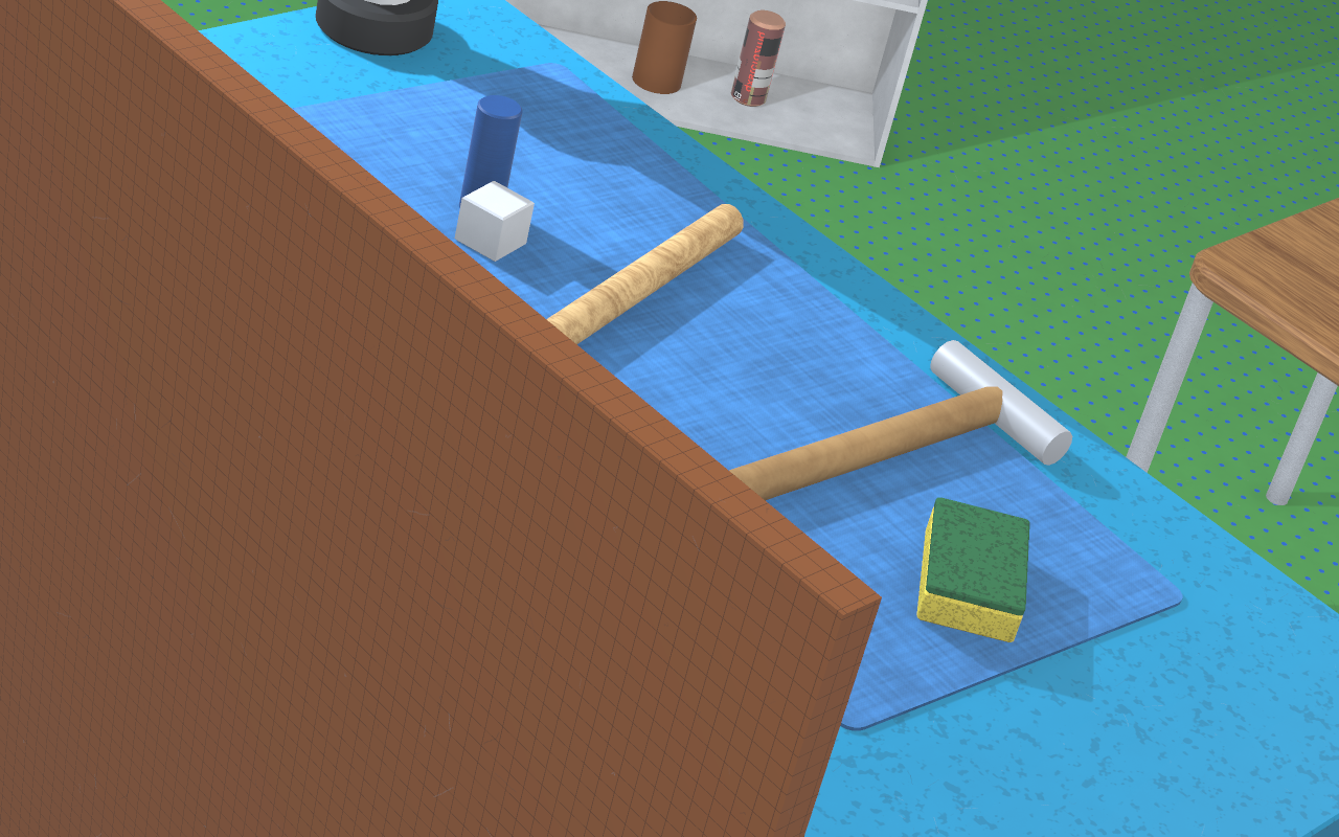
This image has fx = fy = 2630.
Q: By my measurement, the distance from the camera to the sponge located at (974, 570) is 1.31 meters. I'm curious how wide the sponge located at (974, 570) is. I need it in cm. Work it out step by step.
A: Distance from the camera ≈ 131.0 cm (your figure)
Endpoints: (923, 557), (1027, 582)
Span in pixels = √((1027 − 923)² + (582 − 557)²) = 107 px
Physical span = distance from the camera × span in pixels / focal length = 131.0 × 107 / 2630 = 5.3 cm
